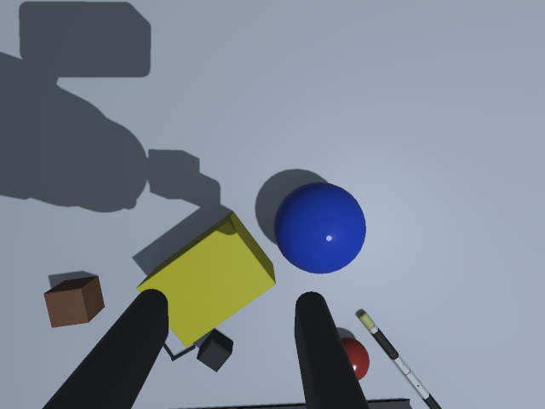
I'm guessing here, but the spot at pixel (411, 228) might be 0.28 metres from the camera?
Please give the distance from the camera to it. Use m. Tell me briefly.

Close to 0.275 metres.

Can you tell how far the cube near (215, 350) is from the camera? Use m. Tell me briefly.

Its depth is about 0.26 metres.

